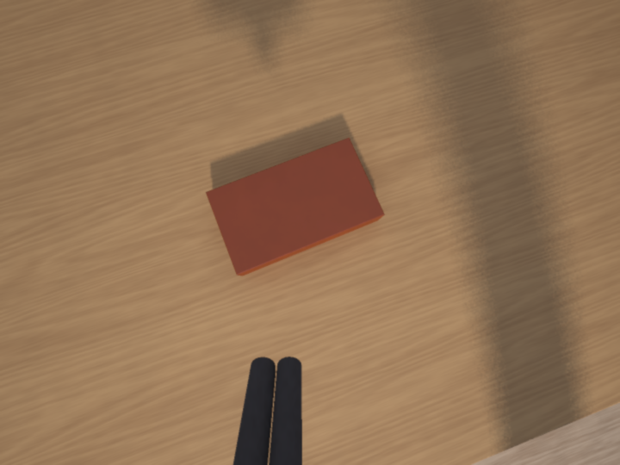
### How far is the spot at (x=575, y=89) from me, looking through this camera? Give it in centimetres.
38.8

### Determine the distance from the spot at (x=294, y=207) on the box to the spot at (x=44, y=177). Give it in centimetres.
28.2

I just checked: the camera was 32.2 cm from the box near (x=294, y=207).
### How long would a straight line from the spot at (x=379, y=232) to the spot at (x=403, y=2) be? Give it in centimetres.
29.7

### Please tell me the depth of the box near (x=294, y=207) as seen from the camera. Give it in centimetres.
32.2

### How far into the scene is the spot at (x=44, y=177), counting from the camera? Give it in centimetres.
35.4

